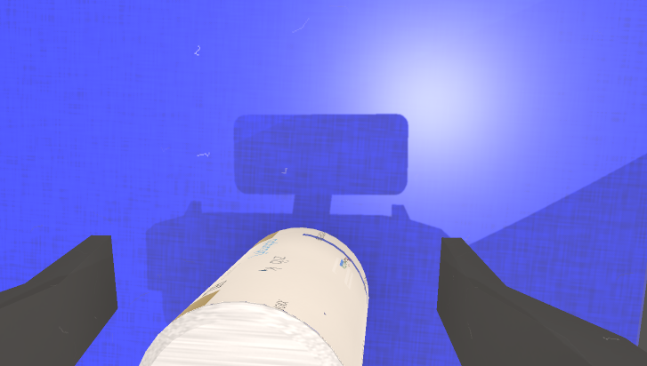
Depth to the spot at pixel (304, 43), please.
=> 26.2 centimeters
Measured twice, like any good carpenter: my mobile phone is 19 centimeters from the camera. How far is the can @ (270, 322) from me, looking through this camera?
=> 15.1 centimeters
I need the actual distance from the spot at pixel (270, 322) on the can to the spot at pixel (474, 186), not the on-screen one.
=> 14.3 centimeters
